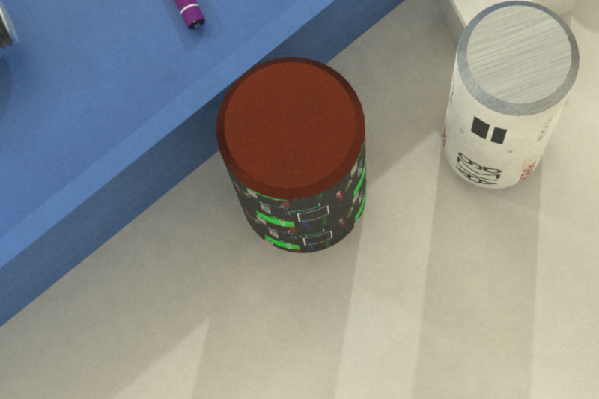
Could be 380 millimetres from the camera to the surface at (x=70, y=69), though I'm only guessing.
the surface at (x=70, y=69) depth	729 millimetres
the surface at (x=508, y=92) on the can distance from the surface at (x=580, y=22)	168 millimetres
